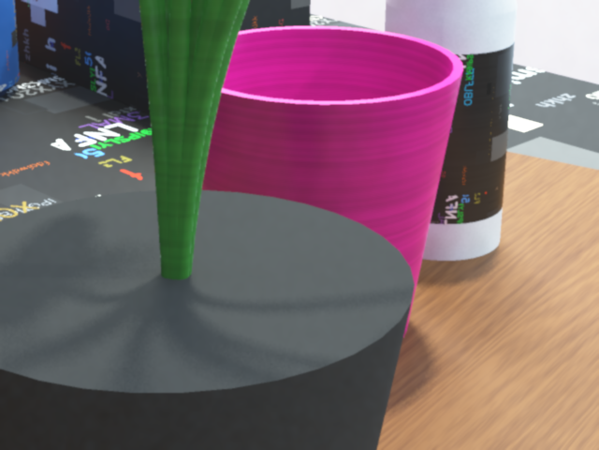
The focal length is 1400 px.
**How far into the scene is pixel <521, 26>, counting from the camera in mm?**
3044

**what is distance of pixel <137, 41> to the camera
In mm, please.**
696

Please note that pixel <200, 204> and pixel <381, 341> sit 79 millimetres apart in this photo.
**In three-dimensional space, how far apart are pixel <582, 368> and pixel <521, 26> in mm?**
2654

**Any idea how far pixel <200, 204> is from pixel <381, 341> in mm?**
79

